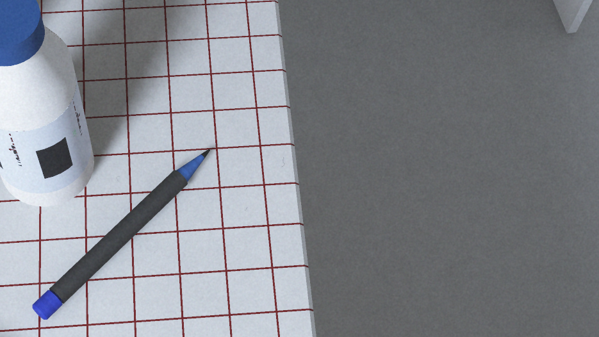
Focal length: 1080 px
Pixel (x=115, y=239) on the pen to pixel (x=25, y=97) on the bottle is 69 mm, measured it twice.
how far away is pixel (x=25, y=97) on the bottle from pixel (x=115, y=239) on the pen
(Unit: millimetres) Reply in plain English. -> I'll go with the given 69 mm.
